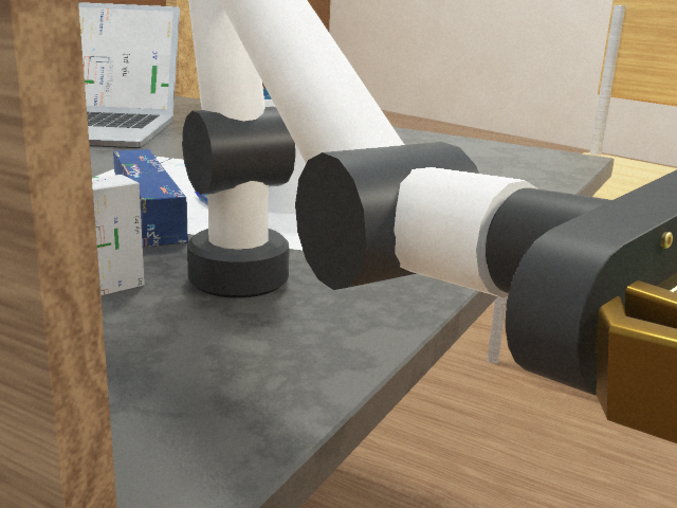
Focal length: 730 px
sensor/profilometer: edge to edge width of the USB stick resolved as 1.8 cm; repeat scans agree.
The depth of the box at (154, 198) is 64.3 cm.
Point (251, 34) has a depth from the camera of 42 cm.
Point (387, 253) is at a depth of 31.1 cm.
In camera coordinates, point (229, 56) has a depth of 52.6 cm.
